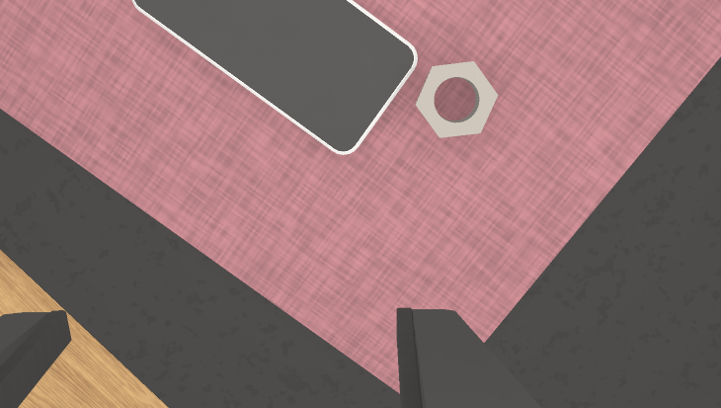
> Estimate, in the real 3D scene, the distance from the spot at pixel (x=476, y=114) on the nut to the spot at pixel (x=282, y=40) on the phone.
roughly 114 mm
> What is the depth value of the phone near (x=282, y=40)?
roughly 358 mm
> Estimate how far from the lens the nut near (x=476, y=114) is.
roughly 345 mm
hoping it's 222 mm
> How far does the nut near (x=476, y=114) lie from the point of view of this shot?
roughly 345 mm
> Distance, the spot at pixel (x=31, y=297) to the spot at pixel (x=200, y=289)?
roughly 1088 mm
